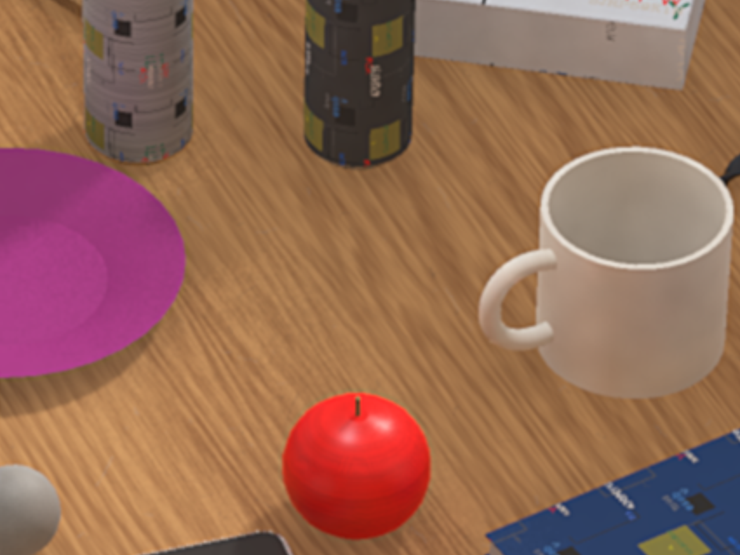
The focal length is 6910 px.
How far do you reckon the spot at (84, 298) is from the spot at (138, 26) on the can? 13 centimeters
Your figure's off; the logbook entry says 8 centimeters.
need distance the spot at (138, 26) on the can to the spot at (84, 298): 8 centimeters
